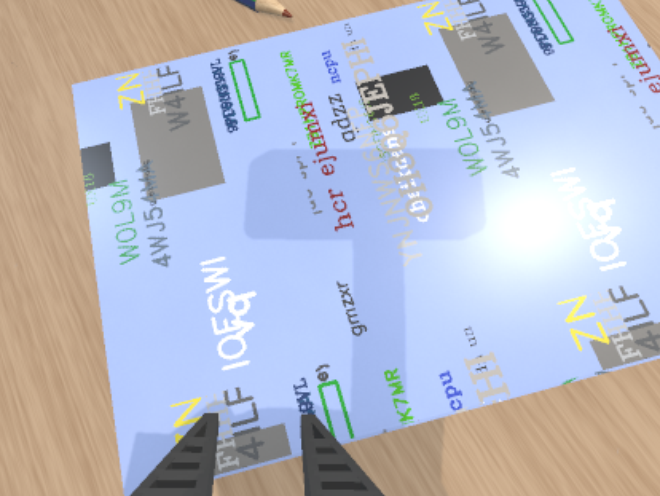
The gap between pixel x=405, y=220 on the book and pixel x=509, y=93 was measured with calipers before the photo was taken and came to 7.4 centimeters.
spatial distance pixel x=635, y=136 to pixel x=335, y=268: 13.2 centimeters
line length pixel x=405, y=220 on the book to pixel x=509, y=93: 7.4 centimeters
